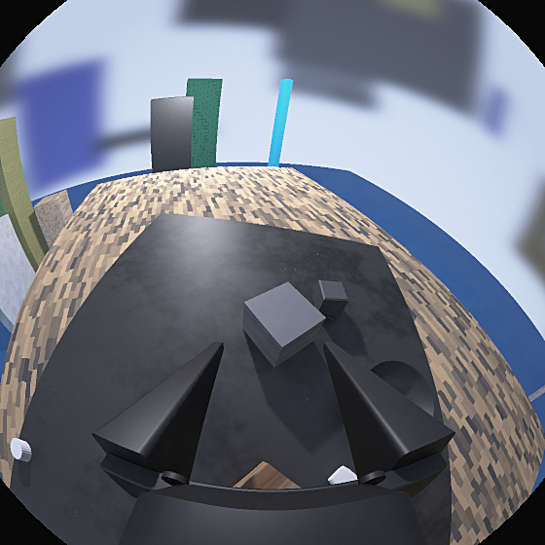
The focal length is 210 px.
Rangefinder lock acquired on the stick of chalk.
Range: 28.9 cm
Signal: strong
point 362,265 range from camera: 29.3 cm
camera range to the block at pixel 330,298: 19.6 cm
